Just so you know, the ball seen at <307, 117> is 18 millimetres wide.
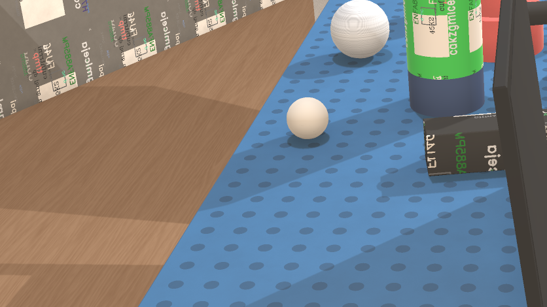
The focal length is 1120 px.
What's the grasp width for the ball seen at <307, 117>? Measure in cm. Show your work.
Real size = 1.8 cm, as given
There's nothing to calculate: the width is 1.8 cm.
